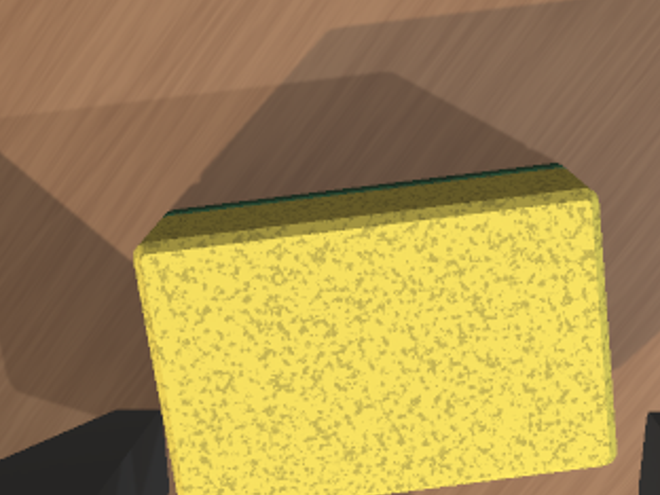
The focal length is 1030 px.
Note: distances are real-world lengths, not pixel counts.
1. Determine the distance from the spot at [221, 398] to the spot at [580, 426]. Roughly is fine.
approx. 7 centimetres
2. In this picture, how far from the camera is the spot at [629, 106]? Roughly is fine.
approx. 23 centimetres
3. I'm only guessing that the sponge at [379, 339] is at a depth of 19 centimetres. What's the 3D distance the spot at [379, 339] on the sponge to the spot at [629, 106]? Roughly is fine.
approx. 8 centimetres
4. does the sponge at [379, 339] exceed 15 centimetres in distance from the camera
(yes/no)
yes
